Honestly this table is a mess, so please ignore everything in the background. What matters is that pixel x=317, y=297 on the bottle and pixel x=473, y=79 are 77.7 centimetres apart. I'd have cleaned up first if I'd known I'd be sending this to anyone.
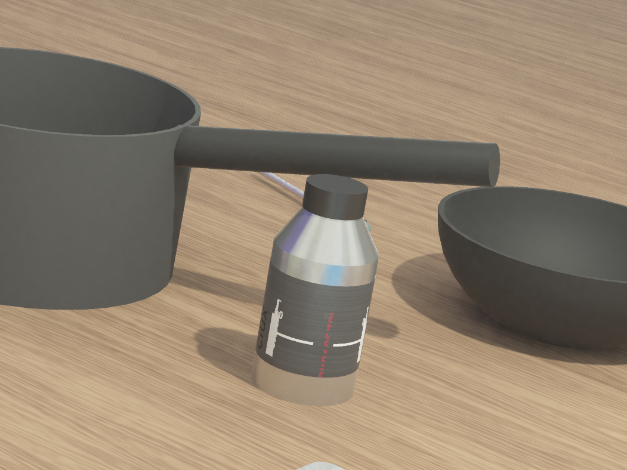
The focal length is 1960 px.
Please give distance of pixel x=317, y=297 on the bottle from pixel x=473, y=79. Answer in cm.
77.7 centimetres.

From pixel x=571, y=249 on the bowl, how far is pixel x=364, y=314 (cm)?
Roughly 25.8 centimetres.

